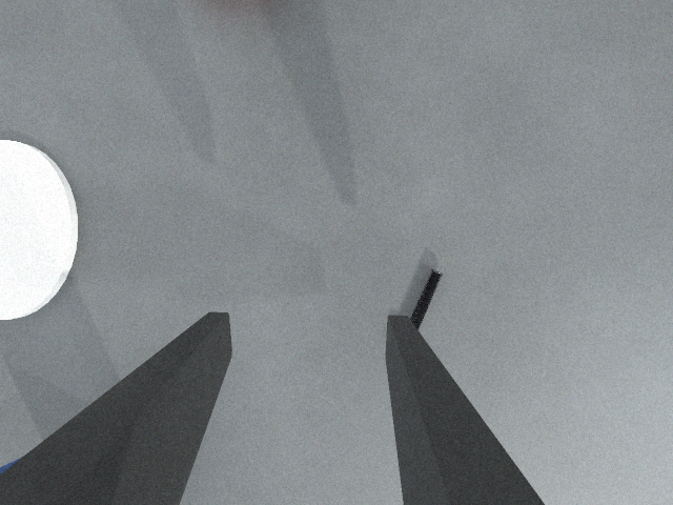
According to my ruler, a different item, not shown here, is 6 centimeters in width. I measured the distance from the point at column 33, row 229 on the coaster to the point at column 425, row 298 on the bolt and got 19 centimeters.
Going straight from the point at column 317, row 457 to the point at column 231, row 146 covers 14 centimeters.
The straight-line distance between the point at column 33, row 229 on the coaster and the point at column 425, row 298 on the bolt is 19 centimeters.
